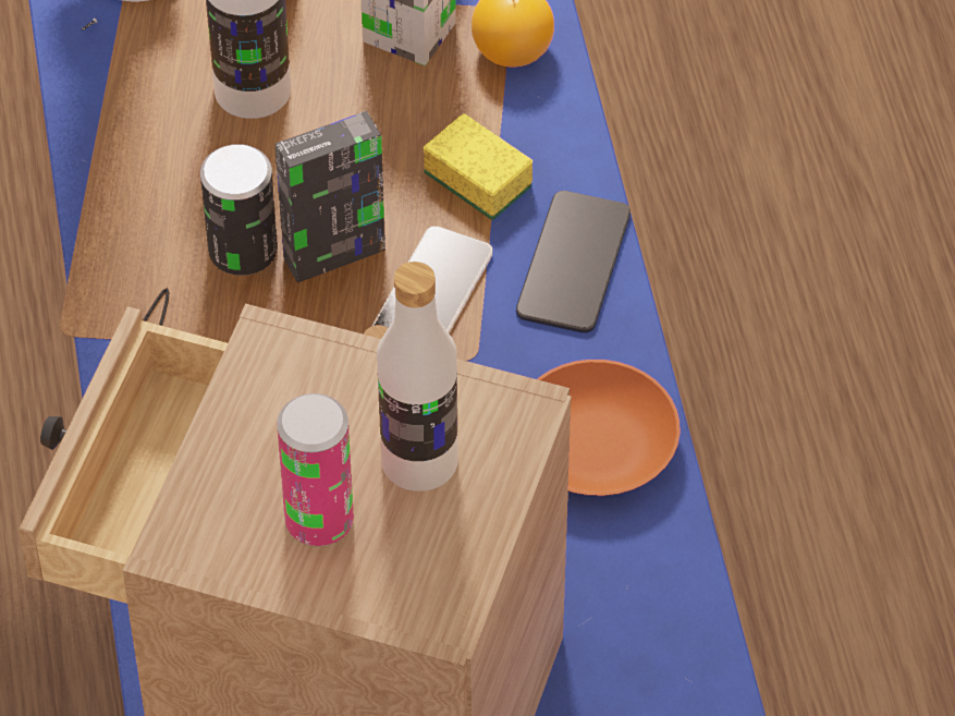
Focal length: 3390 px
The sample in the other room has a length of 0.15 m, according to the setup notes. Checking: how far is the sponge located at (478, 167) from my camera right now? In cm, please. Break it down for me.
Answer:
Real span ≈ 9.9 cm
Endpoints: (435, 137), (519, 195)
Span in pixels = √((519 - 435)² + (195 - 137)²) = 102 px
Depth = focal length · real span / span in pixels = 3390 · 9.9 / 102 = 329.0 cm
